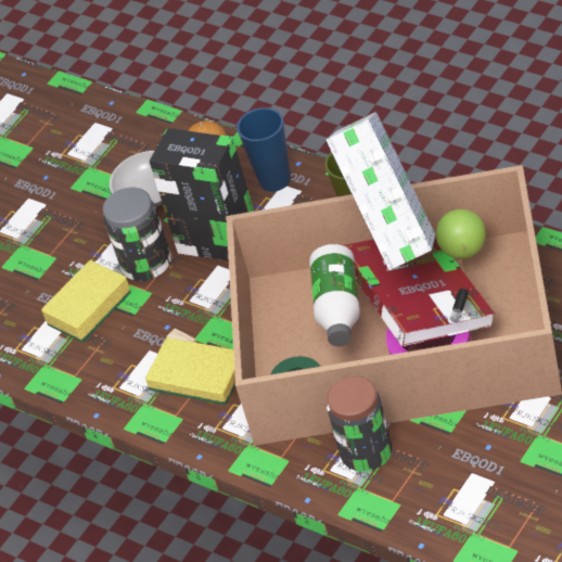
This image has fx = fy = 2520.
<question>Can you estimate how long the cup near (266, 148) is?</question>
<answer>roughly 0.12 m</answer>
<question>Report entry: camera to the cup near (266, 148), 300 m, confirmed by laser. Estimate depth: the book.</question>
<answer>roughly 3.25 m</answer>
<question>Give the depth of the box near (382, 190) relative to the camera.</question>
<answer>roughly 3.1 m</answer>
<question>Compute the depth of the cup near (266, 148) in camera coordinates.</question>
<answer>It looks closer to 3.48 m, so I'd double-check that 300 m.</answer>
